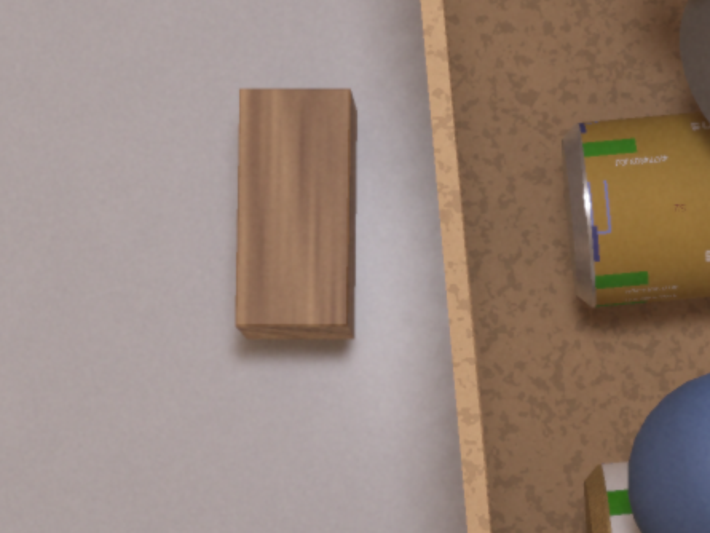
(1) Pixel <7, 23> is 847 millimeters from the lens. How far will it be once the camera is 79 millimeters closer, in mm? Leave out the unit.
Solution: 768
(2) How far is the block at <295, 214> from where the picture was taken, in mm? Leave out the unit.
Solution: 798
